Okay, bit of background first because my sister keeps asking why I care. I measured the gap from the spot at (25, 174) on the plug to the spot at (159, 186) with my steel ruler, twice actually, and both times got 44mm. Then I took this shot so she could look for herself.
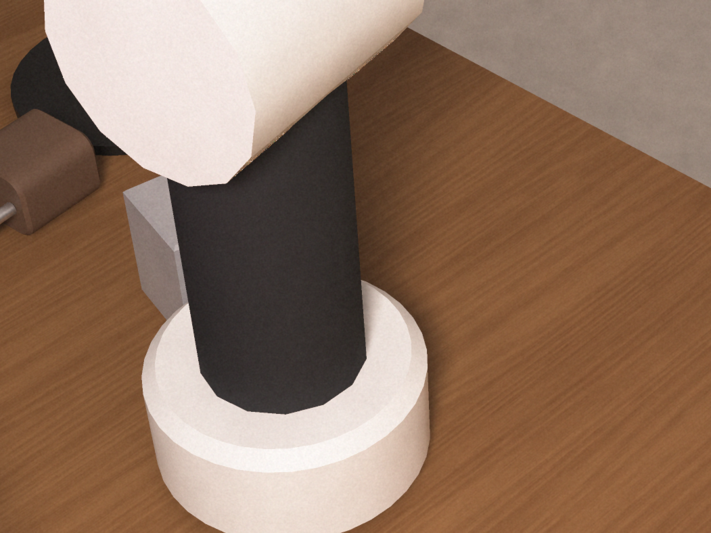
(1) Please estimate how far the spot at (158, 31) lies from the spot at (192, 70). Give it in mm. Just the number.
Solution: 8
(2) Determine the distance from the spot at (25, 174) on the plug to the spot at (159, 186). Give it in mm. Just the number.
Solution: 44
